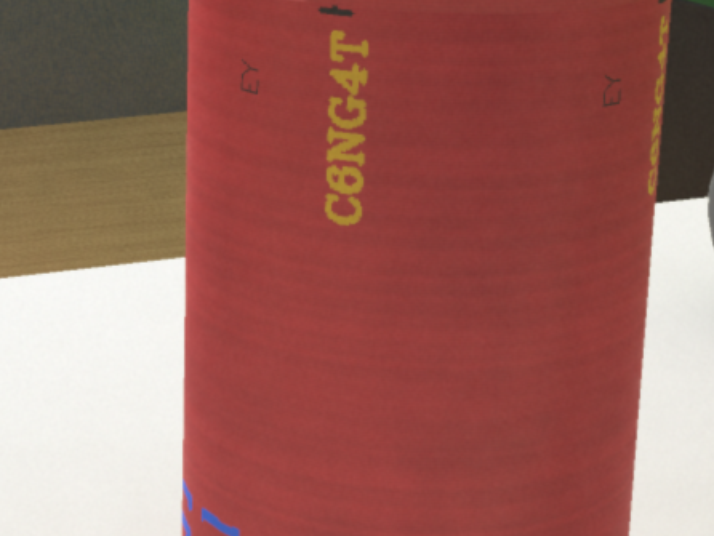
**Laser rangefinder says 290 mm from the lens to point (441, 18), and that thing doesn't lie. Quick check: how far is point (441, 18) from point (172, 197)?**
approximately 2900 mm

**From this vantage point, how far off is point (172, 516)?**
approximately 414 mm

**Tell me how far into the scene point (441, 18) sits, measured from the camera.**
290 mm

